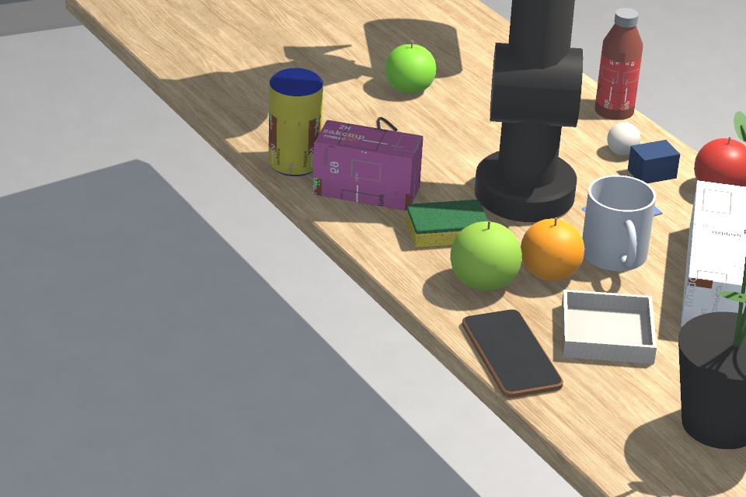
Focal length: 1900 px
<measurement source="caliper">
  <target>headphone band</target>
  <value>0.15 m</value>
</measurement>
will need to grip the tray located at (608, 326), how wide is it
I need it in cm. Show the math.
Depth ≈ 210.7 cm
Endpoints: (562, 323), (654, 329)
Size in pixels = √((654 − 562)² + (329 − 323)²) = 92 px
Actual size = depth × size in pixels / focal length = 210.7 × 92 / 1900 = 10.2 cm
